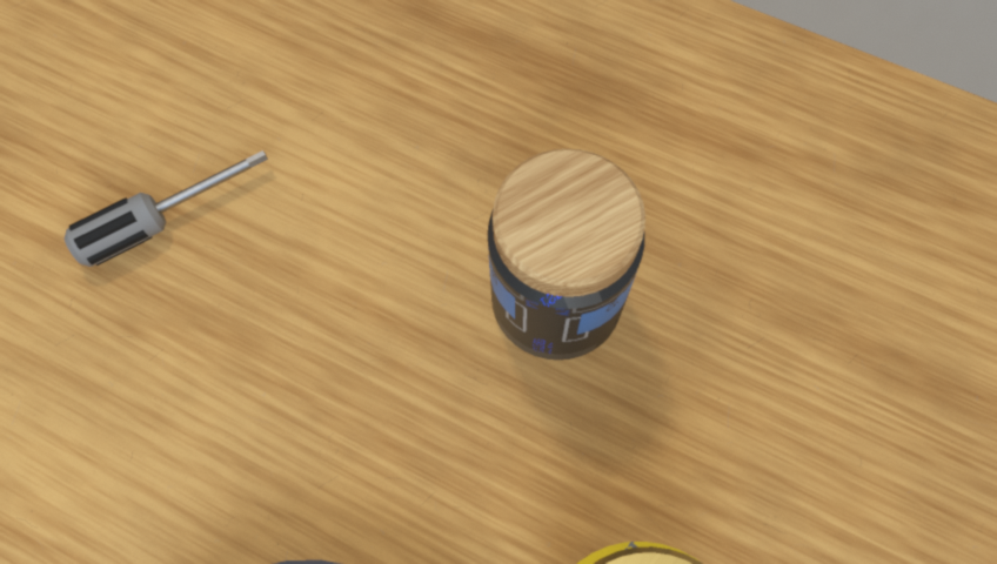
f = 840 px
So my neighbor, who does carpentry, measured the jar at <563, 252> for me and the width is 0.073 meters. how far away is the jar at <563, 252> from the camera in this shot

The depth is 0.382 meters.

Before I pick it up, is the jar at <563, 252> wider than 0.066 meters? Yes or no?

yes

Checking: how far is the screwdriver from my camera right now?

It's 0.497 meters away.

